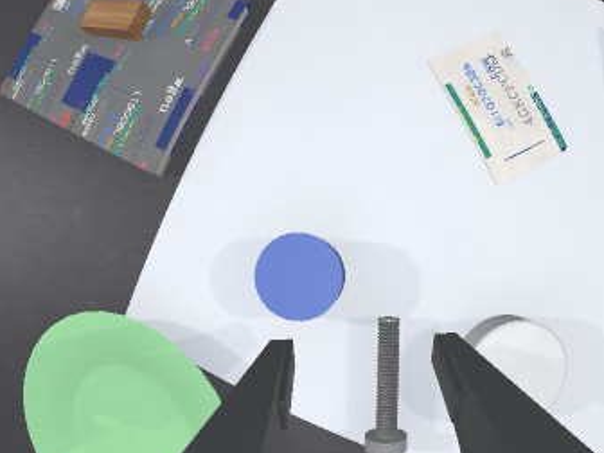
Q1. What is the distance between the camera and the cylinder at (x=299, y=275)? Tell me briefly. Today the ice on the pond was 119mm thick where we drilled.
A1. 200mm or so.

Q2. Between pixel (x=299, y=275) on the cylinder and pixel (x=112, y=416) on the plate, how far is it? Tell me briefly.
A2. Roughly 162mm.

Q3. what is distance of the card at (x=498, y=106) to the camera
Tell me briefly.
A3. Approximately 217mm.

